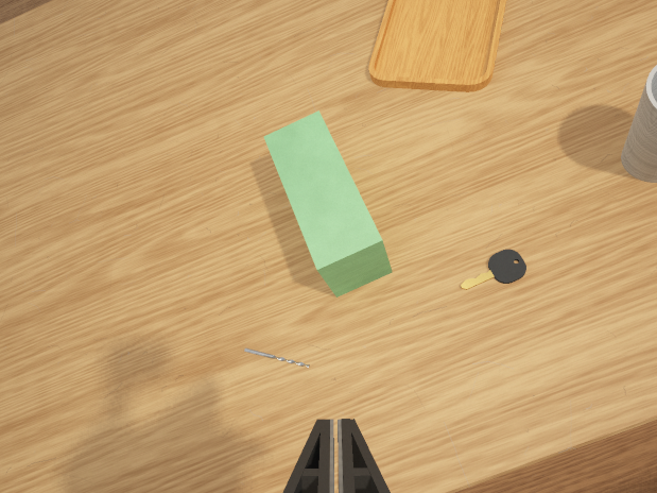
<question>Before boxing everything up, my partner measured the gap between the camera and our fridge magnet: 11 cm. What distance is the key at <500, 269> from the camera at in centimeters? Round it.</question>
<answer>Approx. 38 cm.</answer>
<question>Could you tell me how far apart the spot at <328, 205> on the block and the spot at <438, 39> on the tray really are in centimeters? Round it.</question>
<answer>Approx. 25 cm.</answer>
